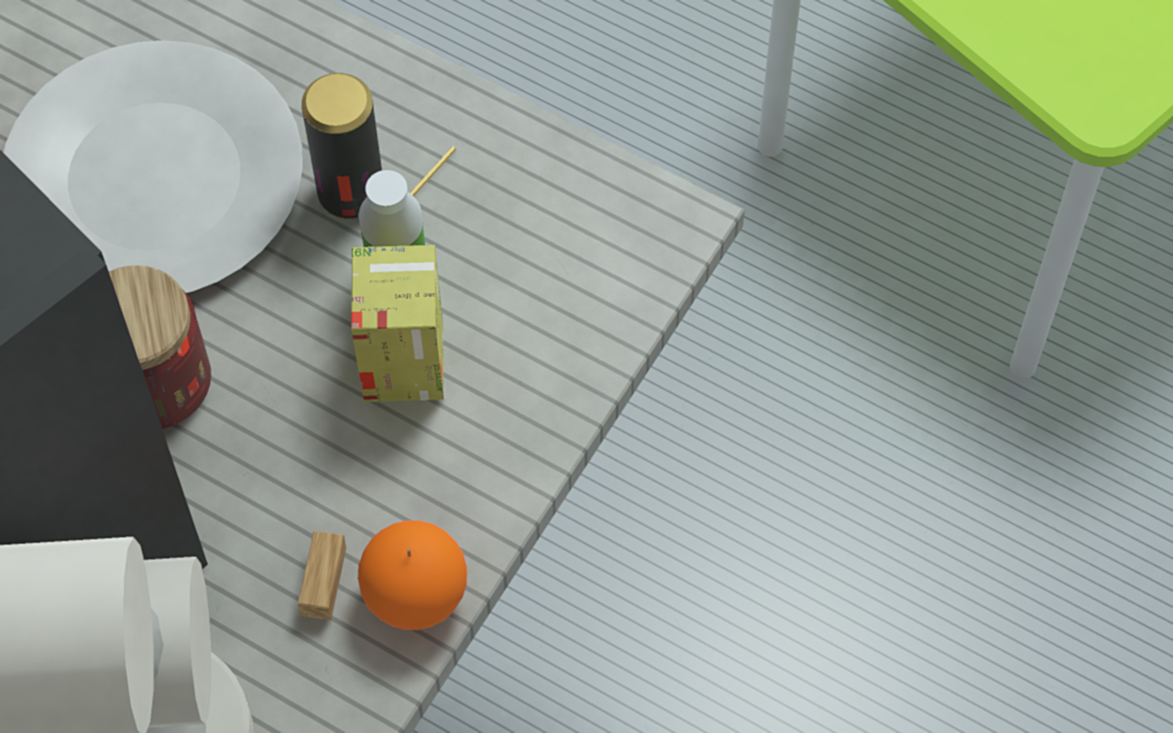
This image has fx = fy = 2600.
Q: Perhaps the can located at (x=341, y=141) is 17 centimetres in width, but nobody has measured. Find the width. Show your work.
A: Depth ≈ 195.1 cm
Edge pixels: (309, 150), (377, 141)
Size in the image = √((377 − 309)² + (150 − 141)²) = 69 px
True size = depth × size in the image / focal length = 195.1 × 69 / 2600 = 5.2 cm
